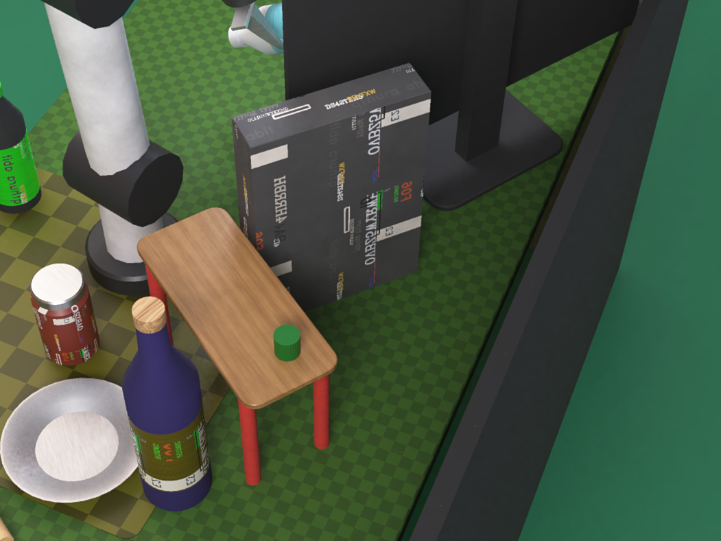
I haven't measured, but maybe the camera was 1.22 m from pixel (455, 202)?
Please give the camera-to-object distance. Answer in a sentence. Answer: Seen from the camera, pixel (455, 202) lies at a depth of 1.7 m.
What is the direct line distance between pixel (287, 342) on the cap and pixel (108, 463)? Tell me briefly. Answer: Straight-line distance, pixel (287, 342) on the cap to pixel (108, 463): 0.28 m.
